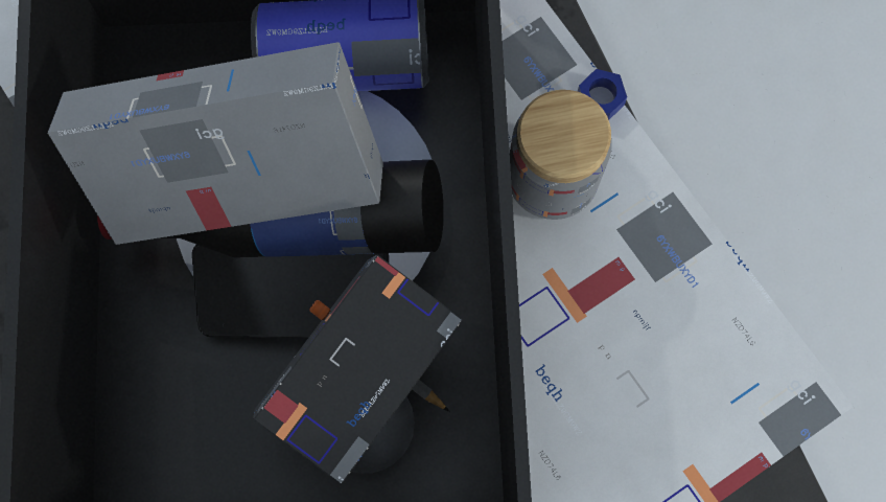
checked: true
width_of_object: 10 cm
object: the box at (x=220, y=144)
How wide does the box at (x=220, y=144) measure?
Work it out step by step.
Physical size: about 10.0 cm (from the question)
No estimate is needed, so the answer is 10.0 cm.
